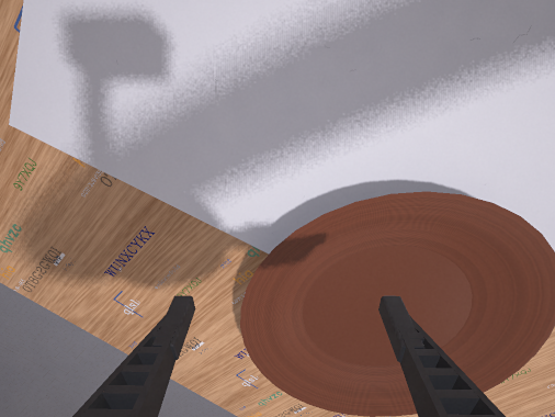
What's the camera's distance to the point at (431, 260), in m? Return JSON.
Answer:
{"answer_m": 0.222}
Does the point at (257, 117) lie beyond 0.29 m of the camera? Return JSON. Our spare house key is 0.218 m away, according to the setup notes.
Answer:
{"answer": false}
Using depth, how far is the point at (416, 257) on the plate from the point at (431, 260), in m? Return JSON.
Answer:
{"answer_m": 0.013}
